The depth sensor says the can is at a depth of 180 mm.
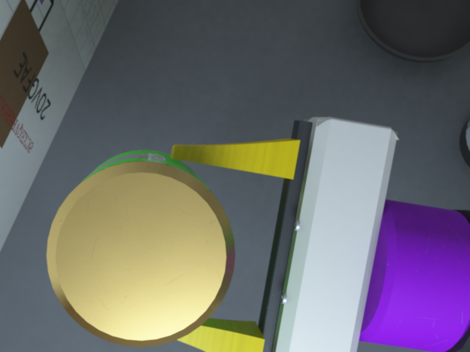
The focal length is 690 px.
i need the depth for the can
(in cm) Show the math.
Distance ≈ 18.0 cm (as stated)
No estimate is needed, so the answer is 18.0 cm.
